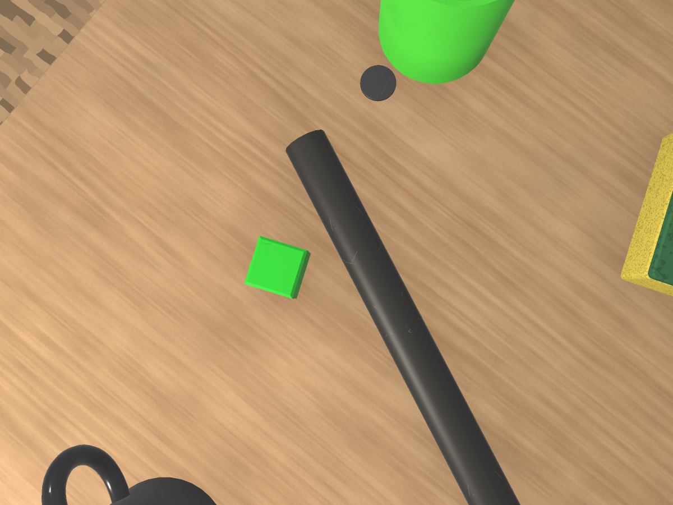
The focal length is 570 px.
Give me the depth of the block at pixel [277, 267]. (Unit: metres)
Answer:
0.308 metres.
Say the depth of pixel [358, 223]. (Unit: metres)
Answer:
0.311 metres.
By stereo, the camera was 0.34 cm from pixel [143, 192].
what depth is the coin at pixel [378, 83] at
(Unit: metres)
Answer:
0.34 metres.
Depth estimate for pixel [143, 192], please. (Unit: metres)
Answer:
I think there's been a mix-up: it looks like 0.341 metres, not 0.34 cm.
